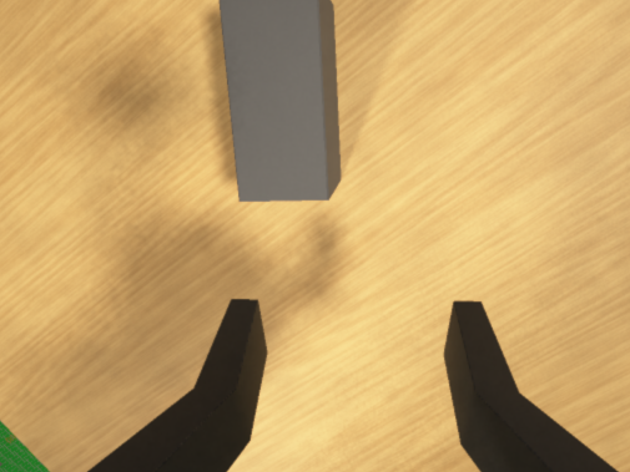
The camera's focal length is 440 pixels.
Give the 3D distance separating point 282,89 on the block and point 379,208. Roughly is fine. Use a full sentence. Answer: A string stretched from point 282,89 on the block to point 379,208 would measure 8 cm.
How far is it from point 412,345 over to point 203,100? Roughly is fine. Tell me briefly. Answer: As the crow flies, point 412,345 to point 203,100 is 15 cm.
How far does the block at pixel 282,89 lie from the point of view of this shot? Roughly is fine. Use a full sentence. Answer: Seen from the camera, the block at pixel 282,89 lies at a depth of 15 cm.
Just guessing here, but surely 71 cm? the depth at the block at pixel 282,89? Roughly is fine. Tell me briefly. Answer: The depth at the block at pixel 282,89 is 15 cm.
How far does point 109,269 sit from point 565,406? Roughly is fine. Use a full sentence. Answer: The segment joining point 565,406 and point 109,269 has a length of 24 cm.
